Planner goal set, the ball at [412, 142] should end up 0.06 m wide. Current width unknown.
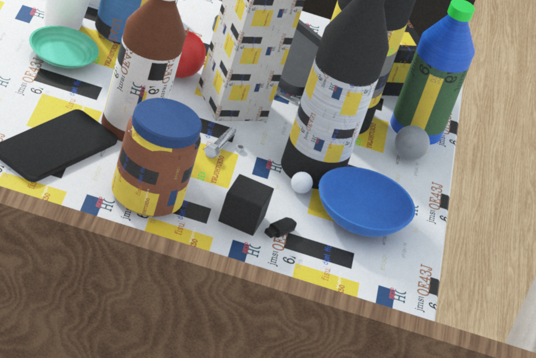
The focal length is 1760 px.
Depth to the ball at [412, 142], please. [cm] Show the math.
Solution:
True span ≈ 4.2 cm
Edges: (394, 143), (429, 143)
Span in the image = 429 - 394 = 35 px
Distance from the camera = focal length * true span / span in the image = 1760 * 4.2 / 35 = 211.2 cm
